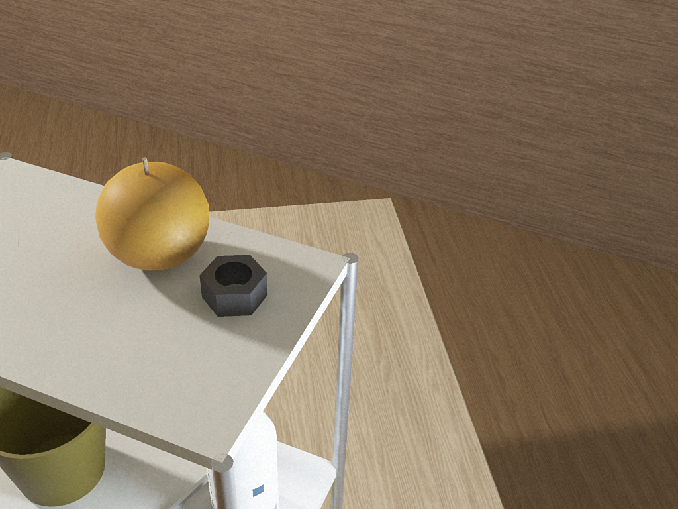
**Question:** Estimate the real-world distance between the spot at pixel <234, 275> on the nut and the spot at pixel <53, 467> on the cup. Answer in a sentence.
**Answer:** I get 0.205 m.

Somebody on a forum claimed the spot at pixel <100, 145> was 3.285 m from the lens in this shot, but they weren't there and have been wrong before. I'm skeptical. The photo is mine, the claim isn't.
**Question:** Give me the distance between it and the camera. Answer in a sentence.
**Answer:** It's 3.167 m away.

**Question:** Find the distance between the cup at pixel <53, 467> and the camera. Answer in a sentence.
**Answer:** I'd say 0.534 m.

